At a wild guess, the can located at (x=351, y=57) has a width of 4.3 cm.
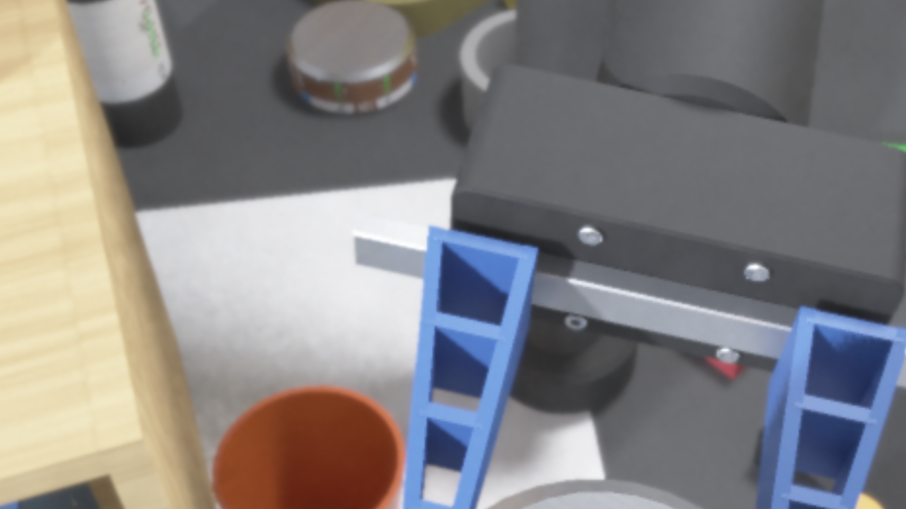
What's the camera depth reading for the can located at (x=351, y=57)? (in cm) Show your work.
Actual size ≈ 8.4 cm
Endpoints: (288, 63), (416, 49)
Apparent size = √((416 - 288)² + (63 - 49)²) = 129 px
Focal length ≈ 1330 px
Distance = focal length · actual size / apparent size = 1330 · 8.4 / 129 = 86.6 cm
